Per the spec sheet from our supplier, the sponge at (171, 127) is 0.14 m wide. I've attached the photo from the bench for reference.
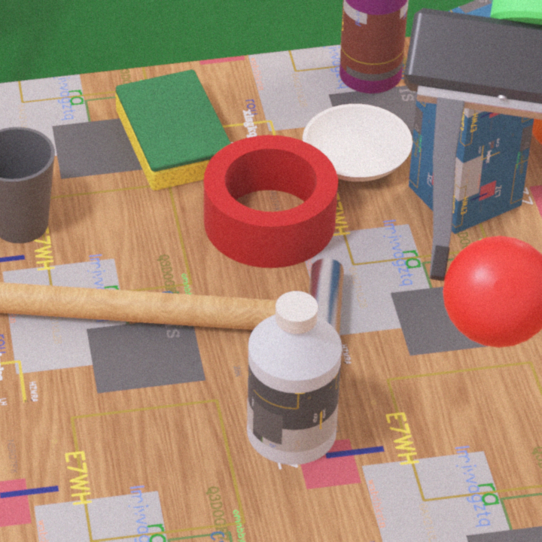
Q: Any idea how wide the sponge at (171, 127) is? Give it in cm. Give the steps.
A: Physical size = 14.0 cm (as stated)
No estimate is needed, so the answer is 14.0 cm.
